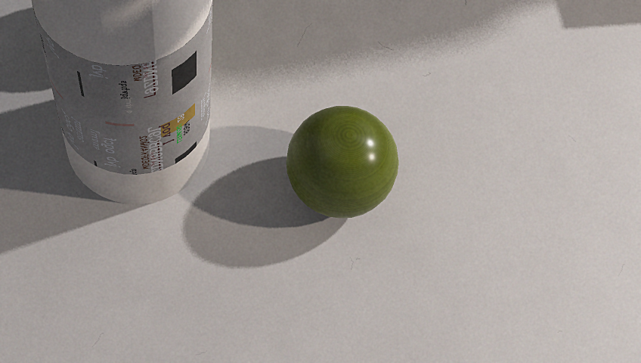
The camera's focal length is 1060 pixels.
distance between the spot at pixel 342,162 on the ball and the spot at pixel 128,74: 5.6 in.
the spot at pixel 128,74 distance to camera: 20.1 in.
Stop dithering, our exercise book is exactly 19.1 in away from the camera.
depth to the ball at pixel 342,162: 23.5 in.
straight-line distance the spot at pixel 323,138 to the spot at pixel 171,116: 3.5 in.
